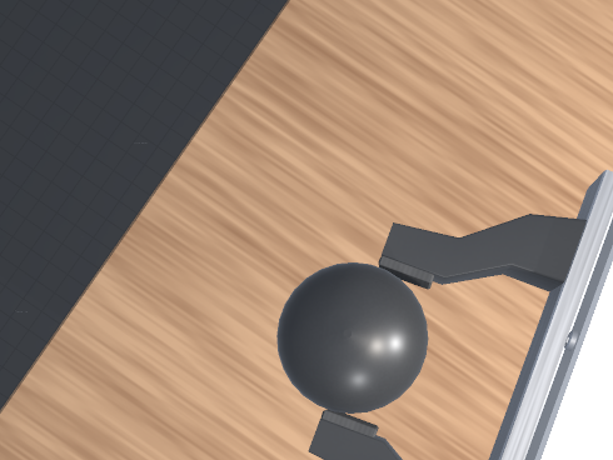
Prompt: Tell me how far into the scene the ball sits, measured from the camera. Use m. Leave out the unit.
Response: 0.198

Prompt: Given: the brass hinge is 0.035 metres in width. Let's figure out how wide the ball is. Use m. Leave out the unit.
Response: 0.038

